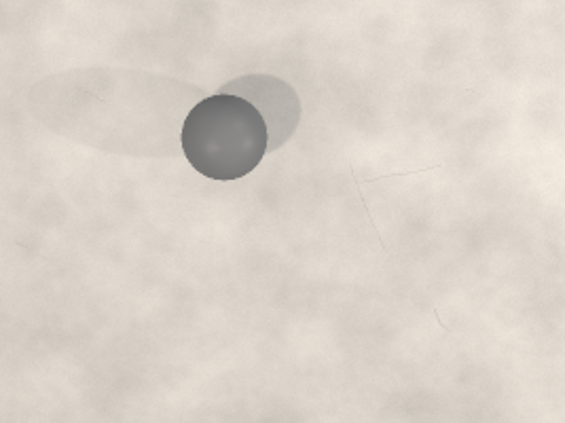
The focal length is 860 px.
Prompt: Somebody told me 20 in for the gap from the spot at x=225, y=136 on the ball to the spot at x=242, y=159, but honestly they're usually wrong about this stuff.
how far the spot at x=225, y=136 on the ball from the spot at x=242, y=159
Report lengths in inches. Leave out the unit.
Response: 0.6

